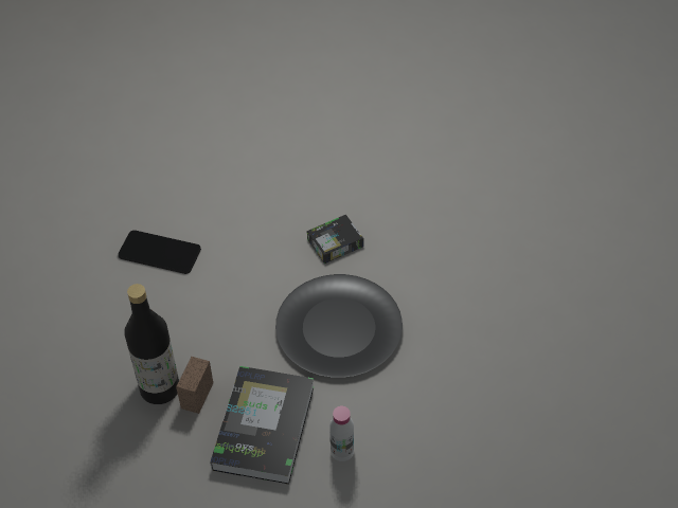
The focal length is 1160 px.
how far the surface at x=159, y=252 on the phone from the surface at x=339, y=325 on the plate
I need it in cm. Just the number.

41

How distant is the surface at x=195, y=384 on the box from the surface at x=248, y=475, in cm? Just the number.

19

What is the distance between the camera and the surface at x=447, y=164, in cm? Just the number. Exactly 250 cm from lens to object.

250

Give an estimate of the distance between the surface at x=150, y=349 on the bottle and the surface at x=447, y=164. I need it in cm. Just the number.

83

